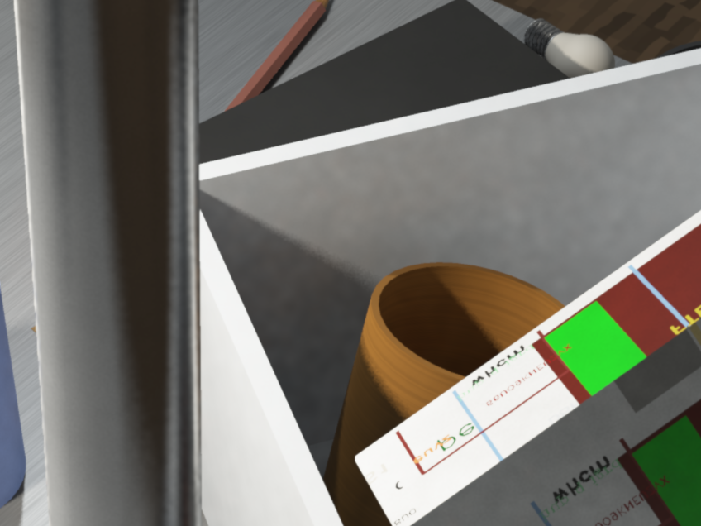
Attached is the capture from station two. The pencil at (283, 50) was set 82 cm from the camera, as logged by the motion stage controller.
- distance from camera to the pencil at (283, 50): 82 cm.
